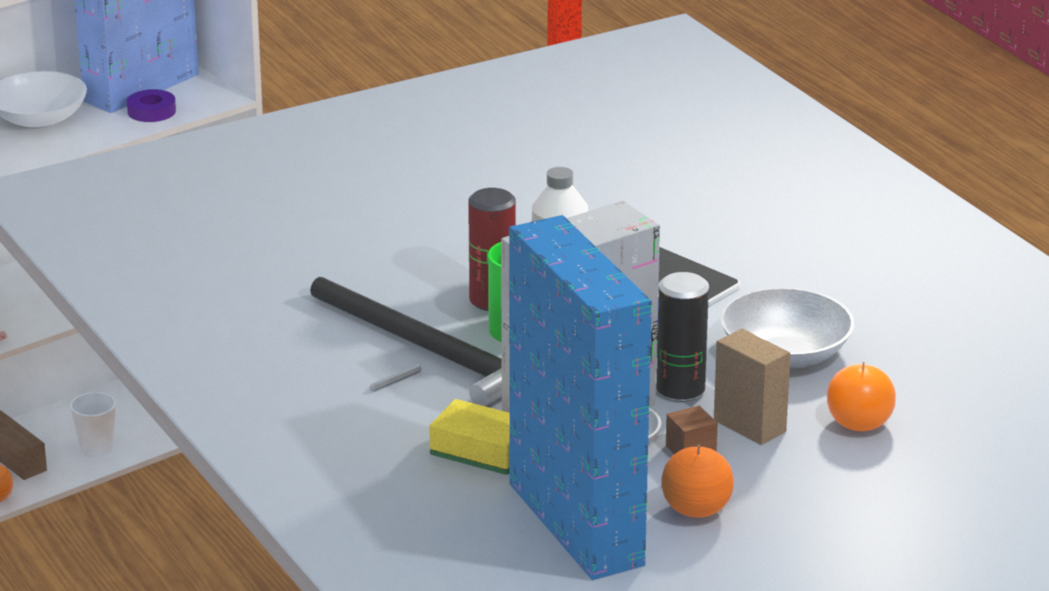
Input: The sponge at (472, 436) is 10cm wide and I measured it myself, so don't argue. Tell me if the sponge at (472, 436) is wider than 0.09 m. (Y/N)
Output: Y
